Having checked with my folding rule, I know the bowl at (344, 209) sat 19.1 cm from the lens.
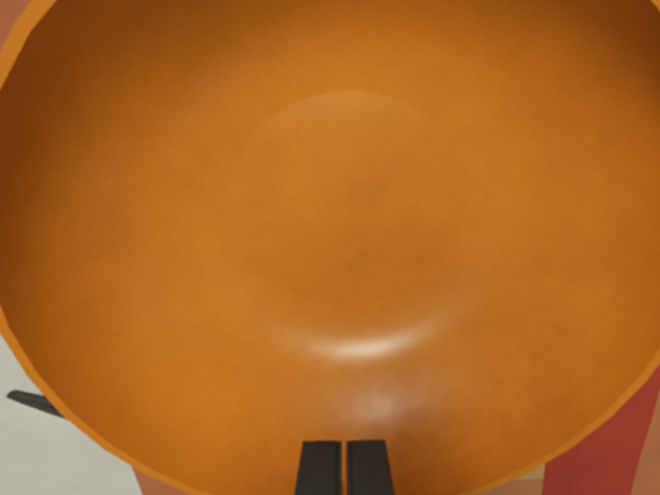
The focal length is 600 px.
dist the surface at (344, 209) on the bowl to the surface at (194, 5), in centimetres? 7.4
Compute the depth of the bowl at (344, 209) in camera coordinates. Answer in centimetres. 19.1
